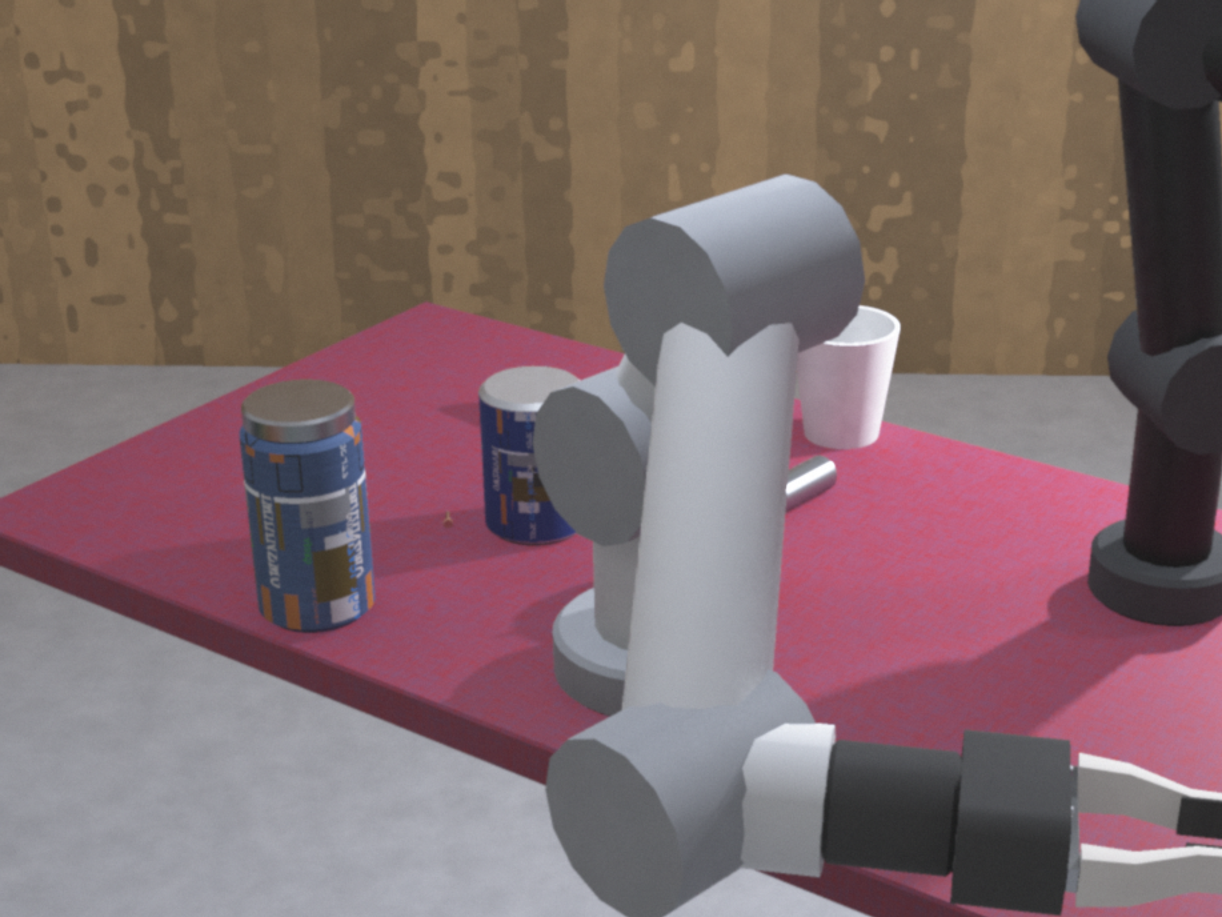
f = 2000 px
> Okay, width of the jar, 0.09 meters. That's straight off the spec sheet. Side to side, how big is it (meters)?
The width across the jar works out to 0.09 meters.
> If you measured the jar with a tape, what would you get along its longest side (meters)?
The overall length of the jar works out to 0.2 meters.
